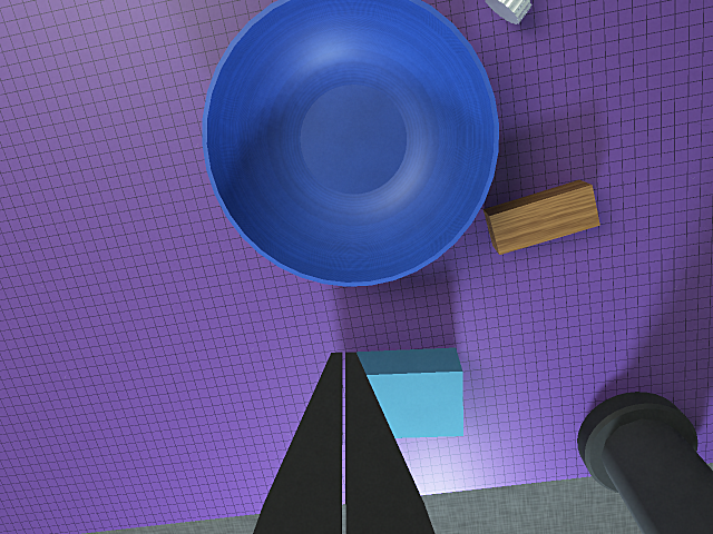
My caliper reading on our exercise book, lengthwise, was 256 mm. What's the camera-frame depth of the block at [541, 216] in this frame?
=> 357 mm
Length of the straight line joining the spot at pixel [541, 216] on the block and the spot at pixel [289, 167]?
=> 184 mm
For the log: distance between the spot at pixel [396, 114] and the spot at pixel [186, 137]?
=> 155 mm
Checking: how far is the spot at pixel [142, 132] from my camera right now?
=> 376 mm
